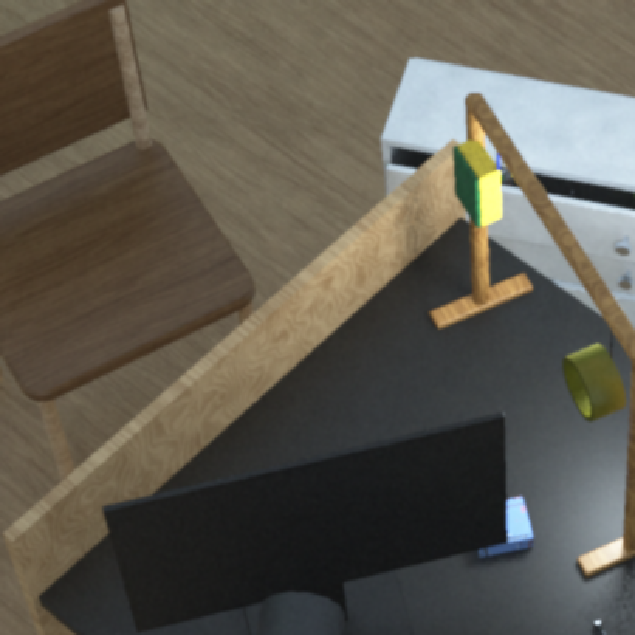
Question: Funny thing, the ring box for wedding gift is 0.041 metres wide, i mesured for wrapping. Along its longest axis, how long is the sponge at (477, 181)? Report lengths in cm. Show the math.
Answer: Distance from the camera ≈ 349.5 cm
Opposite edges: (475, 141), (479, 226)
Span in pixels = √((479 - 475)² + (226 - 141)²) = 85 px
Focal length ≈ 2520 px
Real span = distance from the camera × span in pixels / focal length = 349.5 × 85 / 2520 = 11.8 cm
